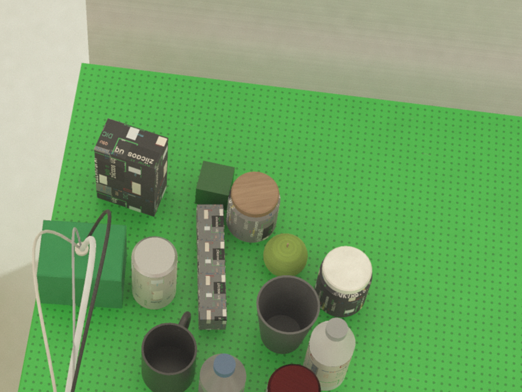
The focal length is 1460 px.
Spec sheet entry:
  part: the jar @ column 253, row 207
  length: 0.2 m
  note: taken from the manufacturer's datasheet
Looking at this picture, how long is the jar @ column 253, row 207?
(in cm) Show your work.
Real size = 20.0 cm (from the question)
There's nothing to calculate: the length is 20.0 cm.
